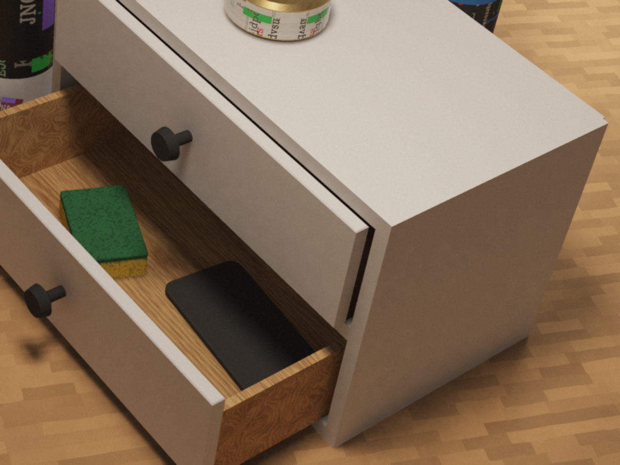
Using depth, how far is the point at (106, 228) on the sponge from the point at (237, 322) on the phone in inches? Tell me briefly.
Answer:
Roughly 5.6 in in a straight line.
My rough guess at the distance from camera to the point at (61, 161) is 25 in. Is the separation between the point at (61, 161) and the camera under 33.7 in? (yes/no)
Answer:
No
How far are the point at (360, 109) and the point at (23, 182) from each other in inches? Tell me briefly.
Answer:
It's about 14.6 in.
